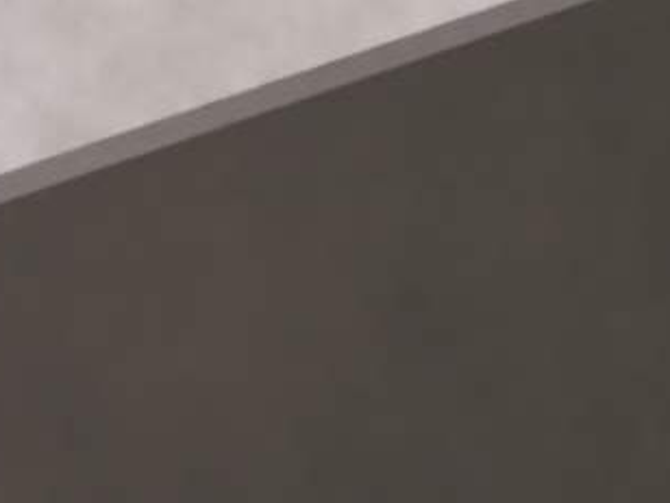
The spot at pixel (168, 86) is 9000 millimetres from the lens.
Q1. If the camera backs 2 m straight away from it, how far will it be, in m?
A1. 11 m

